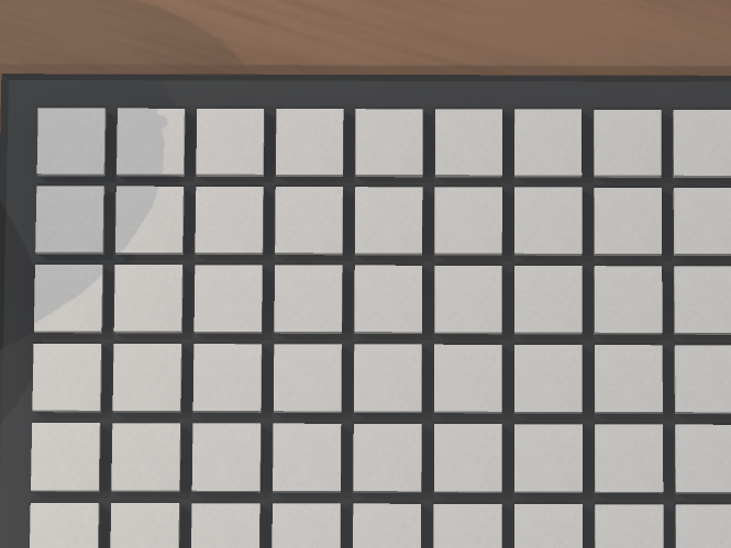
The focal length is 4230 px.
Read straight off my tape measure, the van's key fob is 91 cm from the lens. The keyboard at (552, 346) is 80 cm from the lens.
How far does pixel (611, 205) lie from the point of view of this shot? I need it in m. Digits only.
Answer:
0.804
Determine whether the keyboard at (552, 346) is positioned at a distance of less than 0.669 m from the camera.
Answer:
No
